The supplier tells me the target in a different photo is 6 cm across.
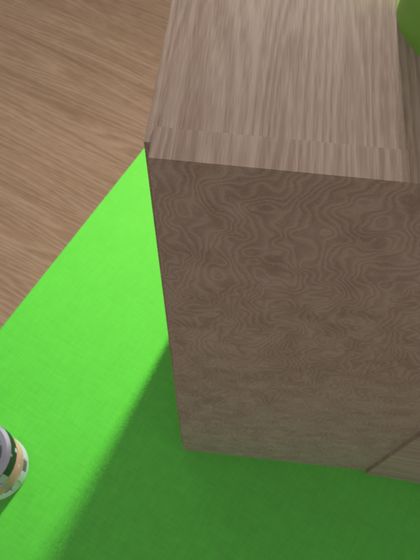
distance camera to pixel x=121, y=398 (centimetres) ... 86
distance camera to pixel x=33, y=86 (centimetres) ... 201
